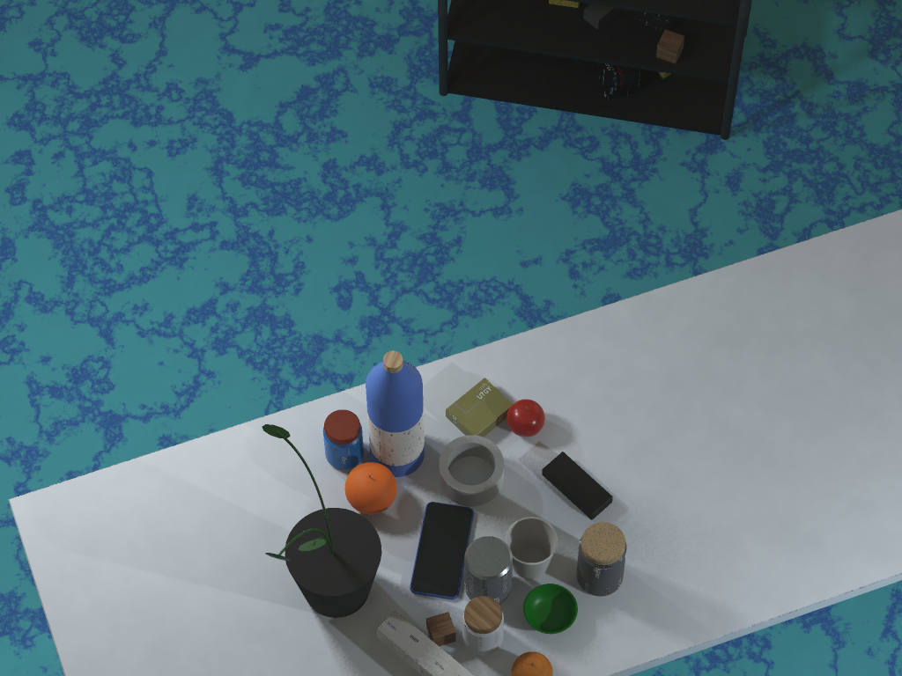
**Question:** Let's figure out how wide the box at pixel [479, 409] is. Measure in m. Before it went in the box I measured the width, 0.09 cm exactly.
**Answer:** It looks closer to 0.09 meters, so I'd double-check that 0.09 cm.

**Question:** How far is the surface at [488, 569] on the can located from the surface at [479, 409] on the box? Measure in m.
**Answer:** 0.33 meters or so.

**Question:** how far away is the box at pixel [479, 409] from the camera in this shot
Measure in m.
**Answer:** Depth: 4.32 meters.

